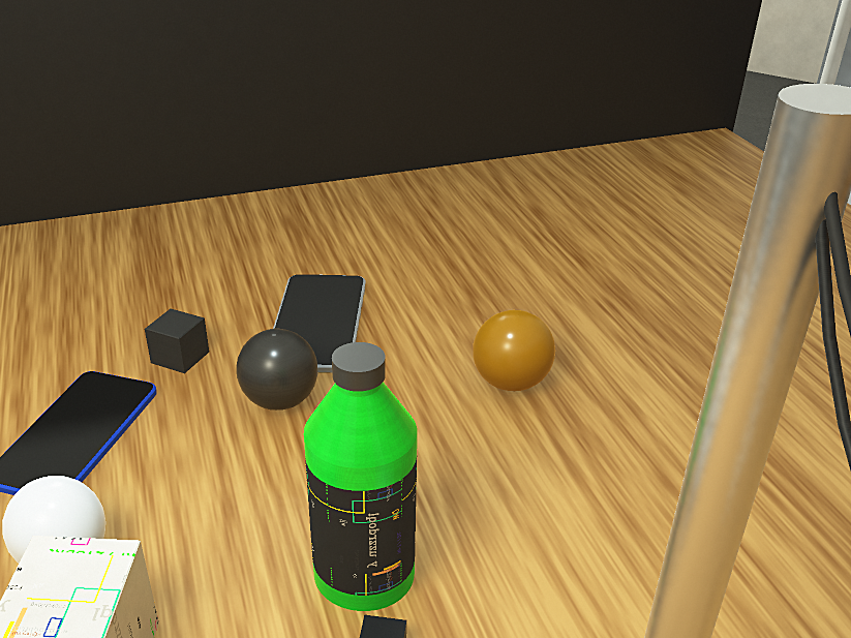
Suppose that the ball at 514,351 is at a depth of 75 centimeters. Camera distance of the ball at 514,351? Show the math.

Distance = 75.0 cm (given)
There's nothing to calculate: the depth is 75.0 cm.
